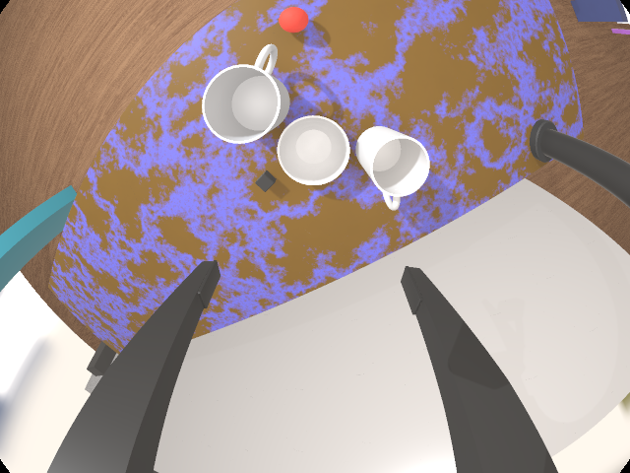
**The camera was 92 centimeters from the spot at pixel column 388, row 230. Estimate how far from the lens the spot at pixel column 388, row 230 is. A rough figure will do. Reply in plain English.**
The distance from the camera to the spot at pixel column 388, row 230 is 92 centimeters.

